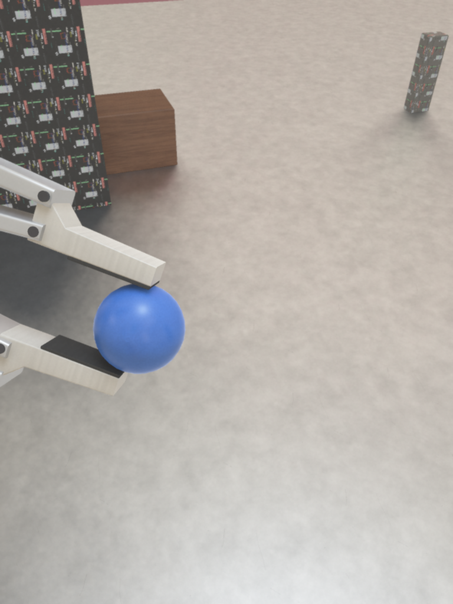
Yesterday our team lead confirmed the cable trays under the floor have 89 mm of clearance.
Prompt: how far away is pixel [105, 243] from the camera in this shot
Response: 213 mm

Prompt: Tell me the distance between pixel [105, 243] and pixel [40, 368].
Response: 62 mm

